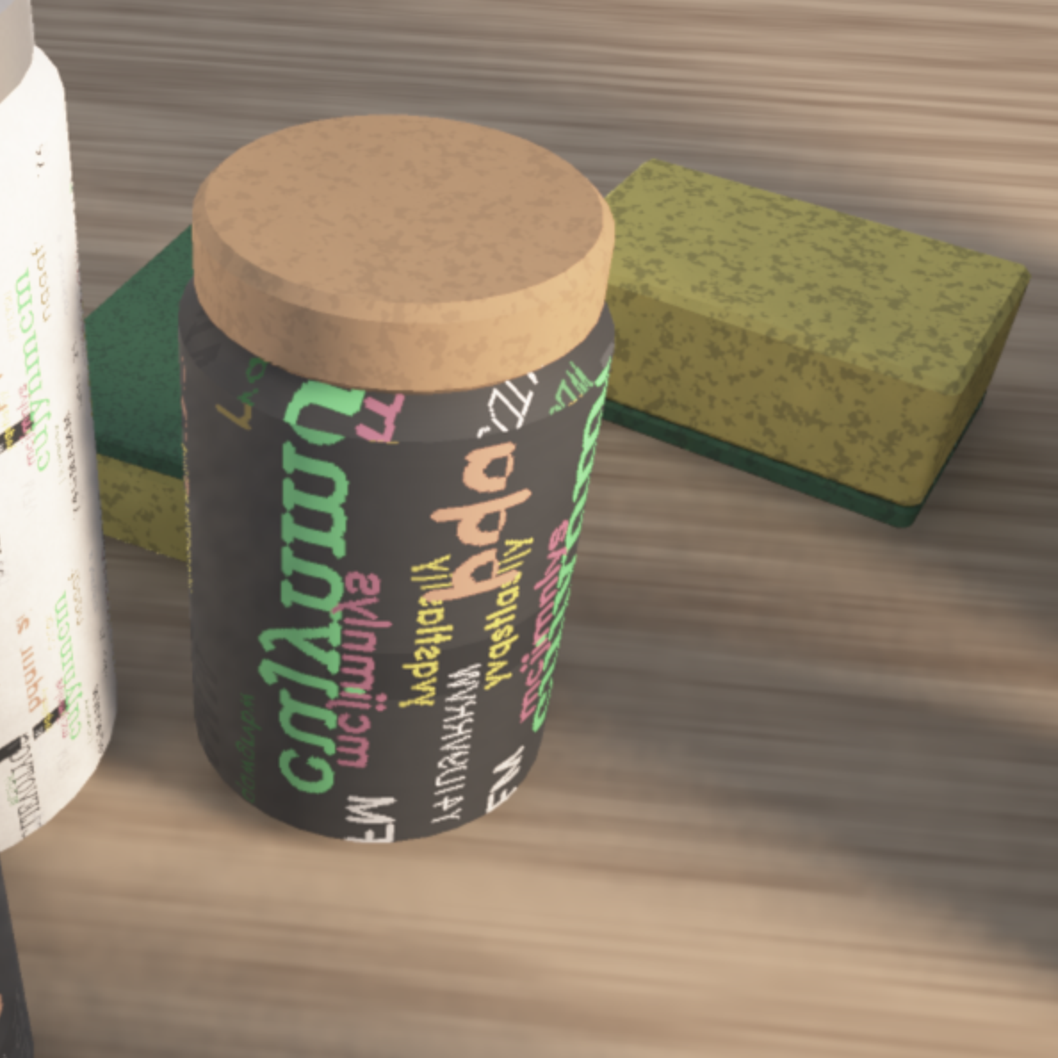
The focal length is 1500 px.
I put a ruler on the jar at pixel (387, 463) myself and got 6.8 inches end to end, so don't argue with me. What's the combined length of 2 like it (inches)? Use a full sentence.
Going by the figure you gave, it's 13.6 inches.

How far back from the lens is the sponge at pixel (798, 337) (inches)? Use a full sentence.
The camera is separated from the sponge at pixel (798, 337) by 18.5 inches.

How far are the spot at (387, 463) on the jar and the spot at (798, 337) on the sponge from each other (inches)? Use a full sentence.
Between the spot at (387, 463) on the jar and the spot at (798, 337) on the sponge, the distance is 9 inches.

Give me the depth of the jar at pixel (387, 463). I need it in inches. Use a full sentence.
The jar at pixel (387, 463) sits 11.7 inches from the camera.

